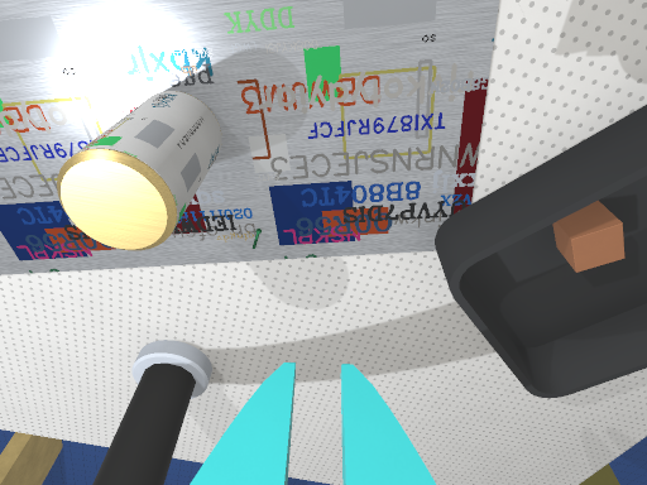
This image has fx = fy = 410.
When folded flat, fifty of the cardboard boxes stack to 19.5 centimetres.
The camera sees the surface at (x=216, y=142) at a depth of 31 centimetres.
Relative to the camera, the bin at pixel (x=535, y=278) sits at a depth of 40.2 centimetres.
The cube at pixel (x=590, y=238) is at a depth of 32.8 centimetres.
